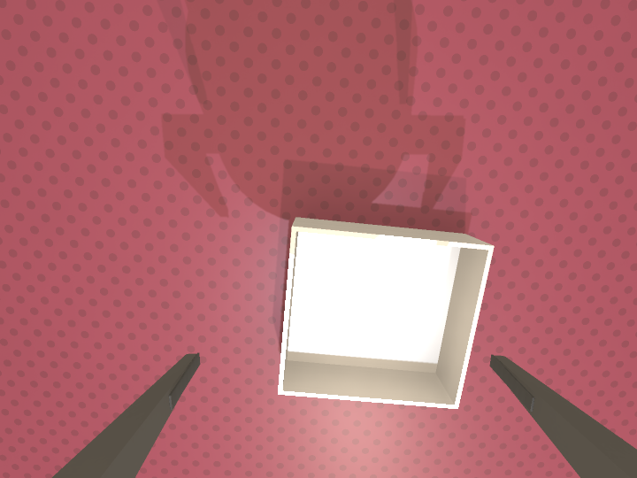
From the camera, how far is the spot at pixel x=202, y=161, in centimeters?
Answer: 19.2 centimetres.
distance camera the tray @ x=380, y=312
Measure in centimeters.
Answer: 21.1 centimetres.
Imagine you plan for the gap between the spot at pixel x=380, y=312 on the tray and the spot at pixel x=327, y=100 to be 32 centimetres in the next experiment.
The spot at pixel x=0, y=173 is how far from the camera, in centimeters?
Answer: 19.3 centimetres.
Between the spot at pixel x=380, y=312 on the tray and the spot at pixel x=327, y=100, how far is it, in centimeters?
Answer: 13.8 centimetres.
